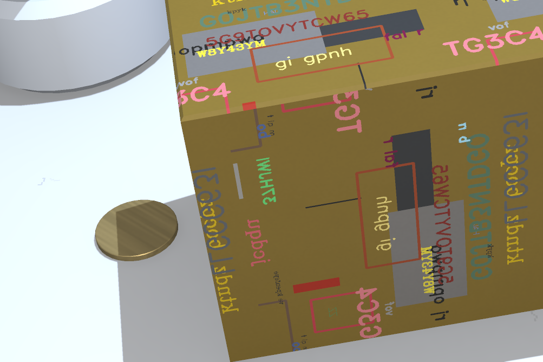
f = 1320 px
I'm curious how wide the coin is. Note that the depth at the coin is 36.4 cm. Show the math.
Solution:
Depth = 36.4 cm (as stated)
Edge pixels: (96, 240), (176, 220)
Apparent size = √((176 - 96)² + (240 - 220)²) = 82 px
True size = depth · apparent size / focal length = 36.4 · 82 / 1320 = 2.3 cm
